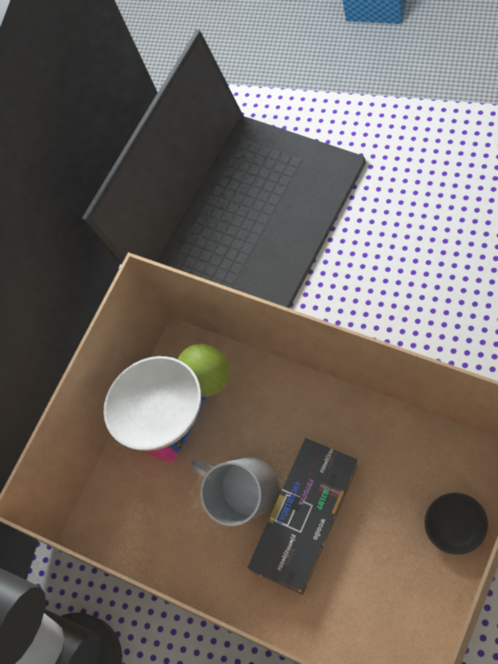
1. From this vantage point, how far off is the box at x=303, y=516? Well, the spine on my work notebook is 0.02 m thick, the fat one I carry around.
1.4 m.
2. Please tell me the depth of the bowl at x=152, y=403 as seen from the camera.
1.42 m.
